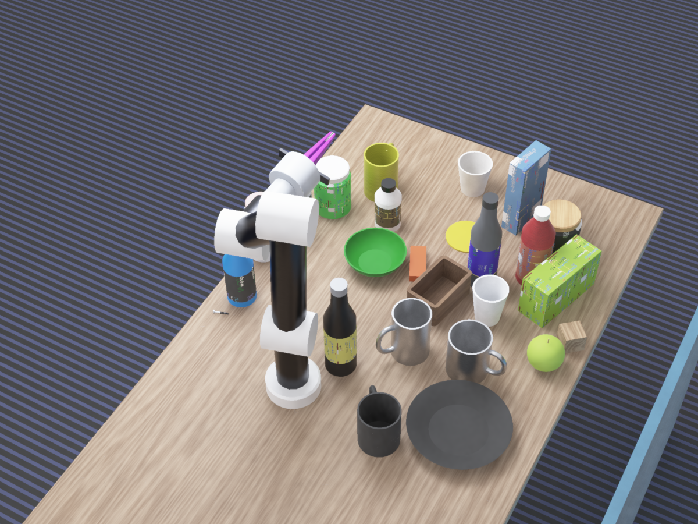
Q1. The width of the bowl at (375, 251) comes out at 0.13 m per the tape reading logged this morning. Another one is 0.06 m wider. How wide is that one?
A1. 0.19 m

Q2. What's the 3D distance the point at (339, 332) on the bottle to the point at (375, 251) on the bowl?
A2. ~0.36 m

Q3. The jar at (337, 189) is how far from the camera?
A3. ~2.4 m

